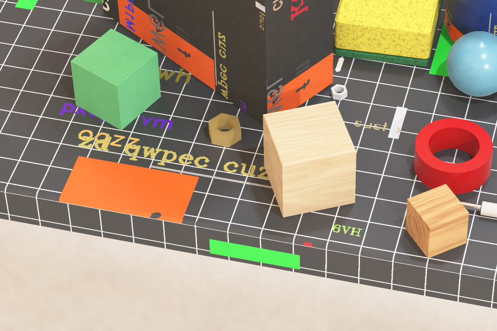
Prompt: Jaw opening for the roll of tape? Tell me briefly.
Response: Measured across, the roll of tape comes to 0.048 metres.

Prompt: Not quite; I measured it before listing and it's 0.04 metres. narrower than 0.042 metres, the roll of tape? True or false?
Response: True.

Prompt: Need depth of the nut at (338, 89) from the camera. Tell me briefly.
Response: Relative to the camera, the nut at (338, 89) sits at a depth of 1.043 metres.

